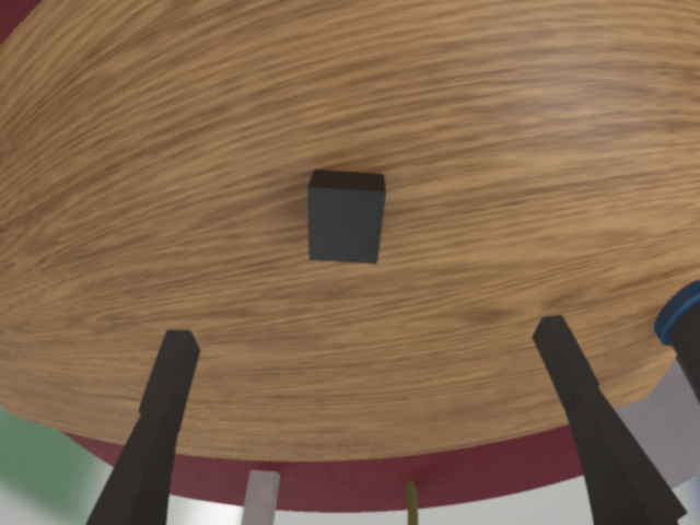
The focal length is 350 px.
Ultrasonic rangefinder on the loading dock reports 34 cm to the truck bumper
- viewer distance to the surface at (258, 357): 32.7 cm
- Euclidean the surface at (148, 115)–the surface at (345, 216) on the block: 14.1 cm
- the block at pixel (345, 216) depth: 19.7 cm
